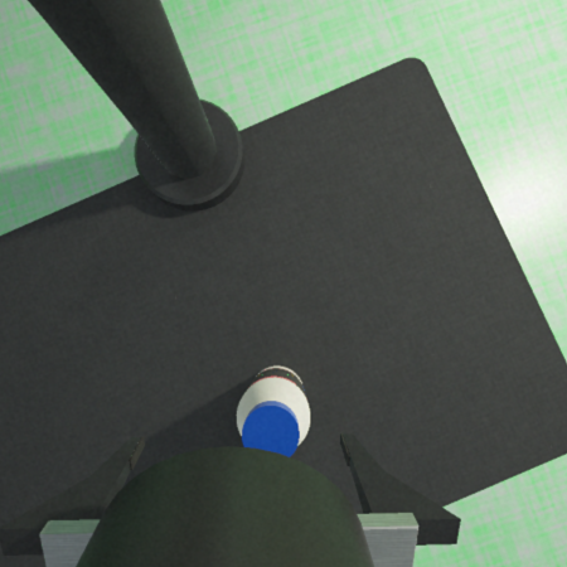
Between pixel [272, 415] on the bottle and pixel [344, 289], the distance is 15.5 cm.
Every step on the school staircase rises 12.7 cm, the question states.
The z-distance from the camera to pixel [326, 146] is 33.4 cm.
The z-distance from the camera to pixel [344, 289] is 31.9 cm.
